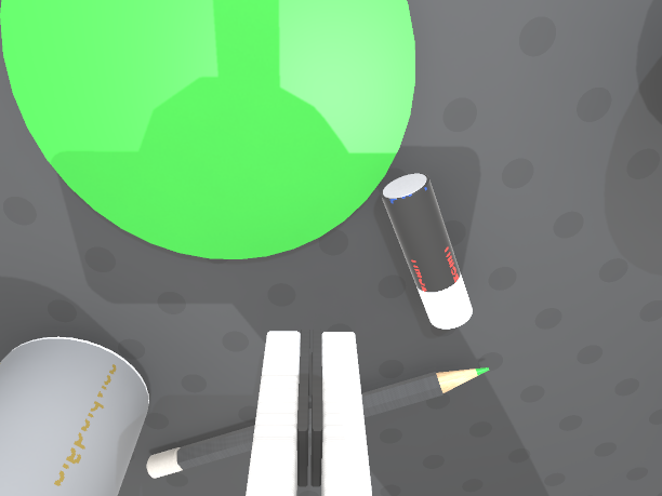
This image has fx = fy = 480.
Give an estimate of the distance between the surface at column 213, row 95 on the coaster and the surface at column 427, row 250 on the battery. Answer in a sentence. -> A straight line from the surface at column 213, row 95 on the coaster to the surface at column 427, row 250 on the battery would be 7.2 cm long.
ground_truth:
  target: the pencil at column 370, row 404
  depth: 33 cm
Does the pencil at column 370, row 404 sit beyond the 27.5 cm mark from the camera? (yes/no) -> yes
